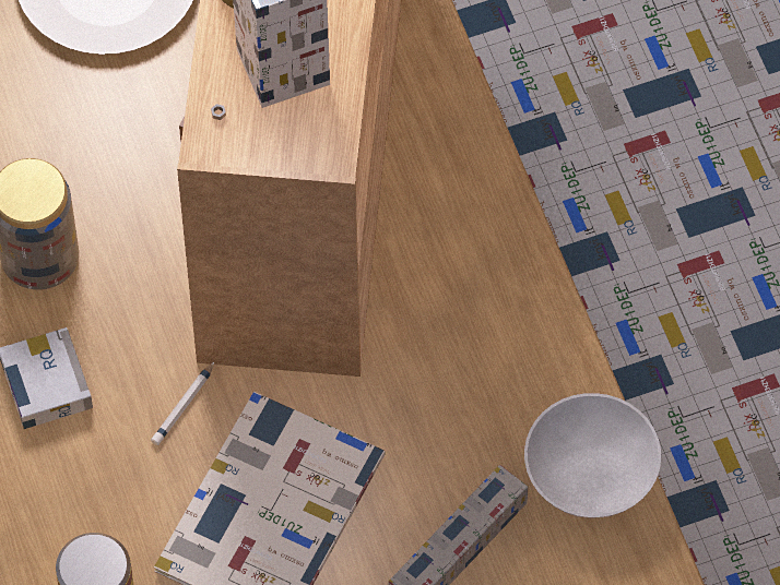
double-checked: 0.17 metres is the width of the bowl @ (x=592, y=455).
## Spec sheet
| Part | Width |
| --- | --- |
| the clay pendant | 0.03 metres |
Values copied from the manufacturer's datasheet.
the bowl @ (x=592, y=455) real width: 0.17 metres.
